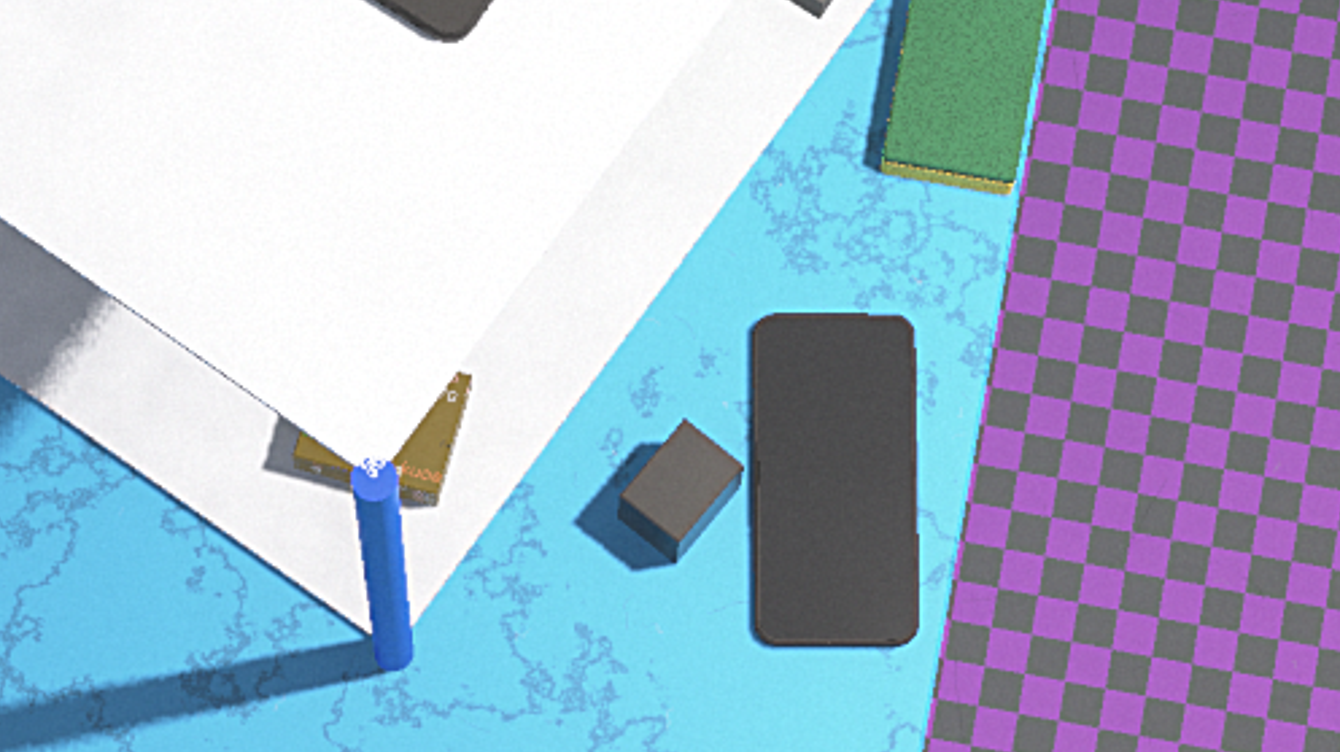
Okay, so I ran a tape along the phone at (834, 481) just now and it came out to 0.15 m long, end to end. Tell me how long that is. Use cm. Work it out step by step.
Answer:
Physical size ≈ 15.0 cm (from the question)
There's nothing to calculate: the length is 15.0 cm.
